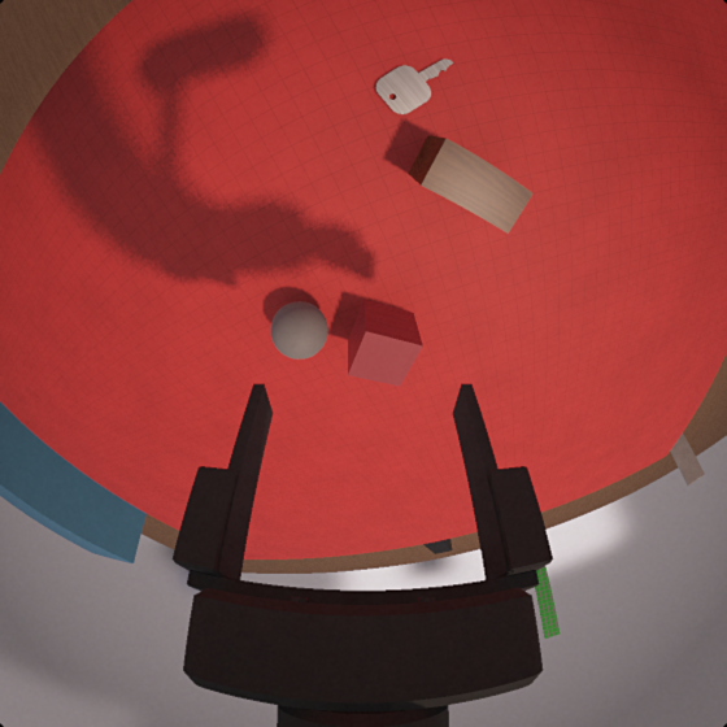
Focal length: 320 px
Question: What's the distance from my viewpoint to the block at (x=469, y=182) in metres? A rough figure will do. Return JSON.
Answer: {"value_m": 0.13}

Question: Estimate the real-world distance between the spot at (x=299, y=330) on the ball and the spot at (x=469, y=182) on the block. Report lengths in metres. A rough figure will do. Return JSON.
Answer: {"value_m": 0.13}

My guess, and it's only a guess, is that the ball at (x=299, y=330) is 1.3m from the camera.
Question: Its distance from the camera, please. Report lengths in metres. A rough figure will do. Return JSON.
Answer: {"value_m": 0.2}

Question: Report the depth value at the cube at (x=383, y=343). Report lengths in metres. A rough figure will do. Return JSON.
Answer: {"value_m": 0.2}

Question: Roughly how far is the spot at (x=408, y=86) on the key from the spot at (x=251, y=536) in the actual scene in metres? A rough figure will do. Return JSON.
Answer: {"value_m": 0.77}

